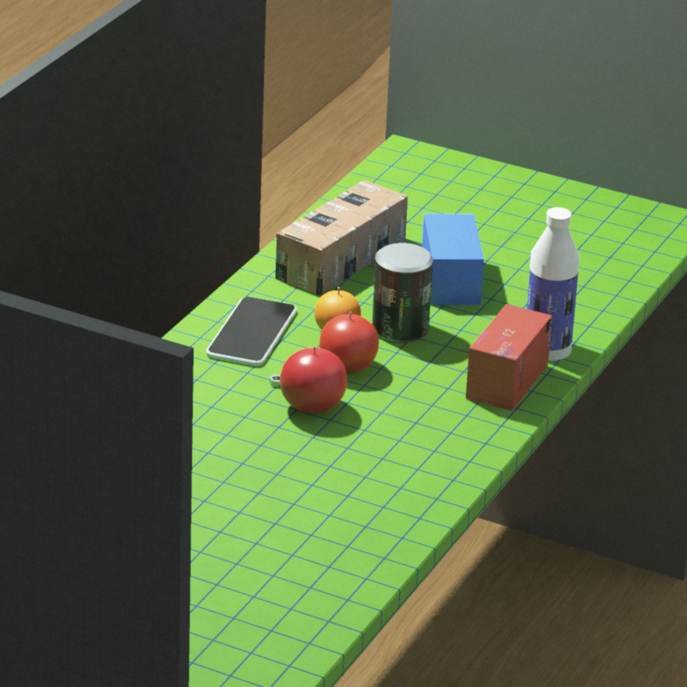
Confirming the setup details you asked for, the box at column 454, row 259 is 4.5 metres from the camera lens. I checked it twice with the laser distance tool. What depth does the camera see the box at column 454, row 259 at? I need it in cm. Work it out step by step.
Depth ≈ 450.0 cm, as given
Answer: 450.0 cm
